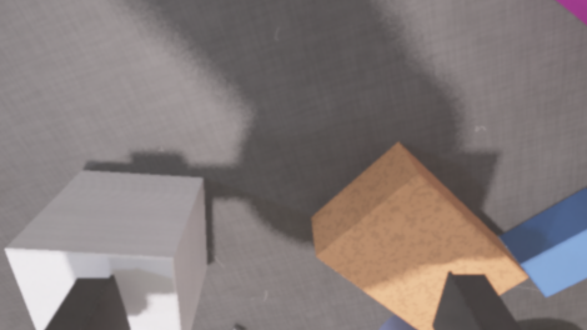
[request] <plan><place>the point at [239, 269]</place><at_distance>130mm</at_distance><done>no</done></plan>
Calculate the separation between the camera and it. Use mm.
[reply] 170
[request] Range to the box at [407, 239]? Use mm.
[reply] 131
